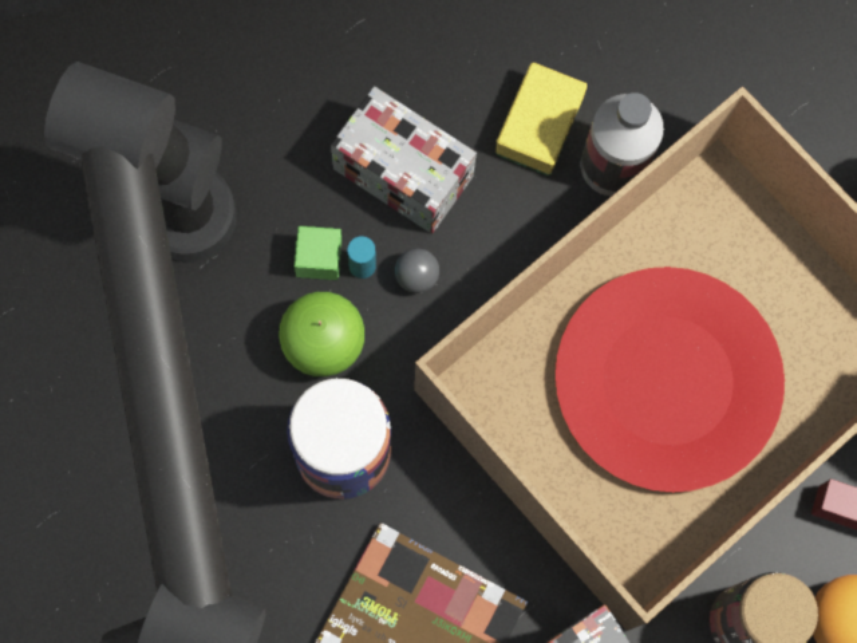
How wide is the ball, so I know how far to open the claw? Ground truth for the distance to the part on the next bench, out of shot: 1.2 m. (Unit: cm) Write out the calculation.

Distance ≈ 155.7 cm
Edge pixels: (395, 271), (438, 271)
Span in pixels = 438 − 395 = 43 px
Focal length ≈ 1640 px
True span = distance × span in pixels / focal length = 155.7 × 43 / 1640 = 4.1 cm
